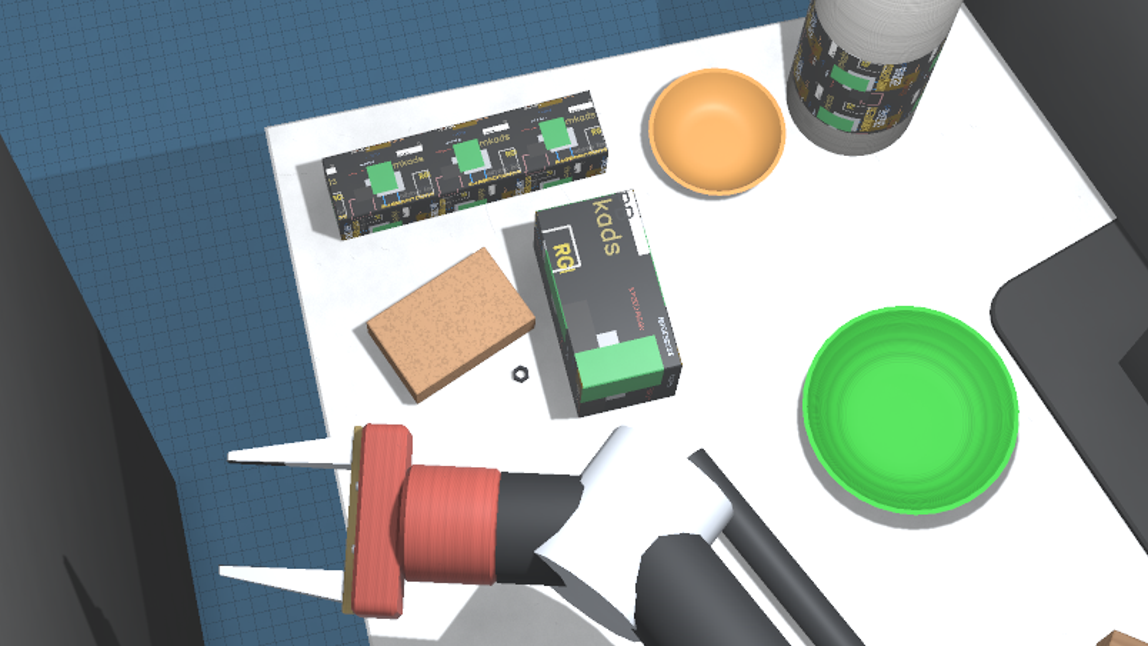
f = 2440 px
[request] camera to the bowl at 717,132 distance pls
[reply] 1.65 metres.
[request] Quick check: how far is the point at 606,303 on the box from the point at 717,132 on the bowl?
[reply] 0.18 metres.
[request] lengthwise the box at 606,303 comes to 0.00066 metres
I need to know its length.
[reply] It looks closer to 0.13 metres, so I'd double-check that 0.00066 metres.
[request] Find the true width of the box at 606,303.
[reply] 0.07 metres.
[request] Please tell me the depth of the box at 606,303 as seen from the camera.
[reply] 1.54 metres.
